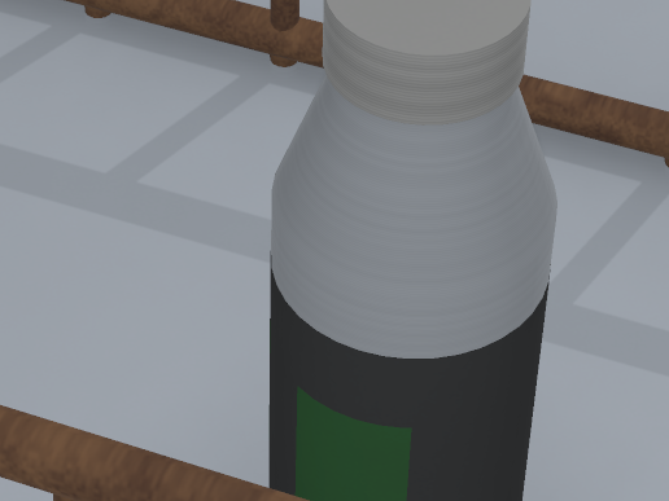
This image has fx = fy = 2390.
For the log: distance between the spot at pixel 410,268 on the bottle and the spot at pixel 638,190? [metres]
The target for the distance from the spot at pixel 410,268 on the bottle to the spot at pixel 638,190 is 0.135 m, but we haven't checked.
0.168
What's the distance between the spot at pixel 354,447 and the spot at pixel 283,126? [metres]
0.155
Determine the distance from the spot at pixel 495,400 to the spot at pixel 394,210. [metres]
0.045
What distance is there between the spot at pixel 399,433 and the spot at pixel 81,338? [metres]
0.117
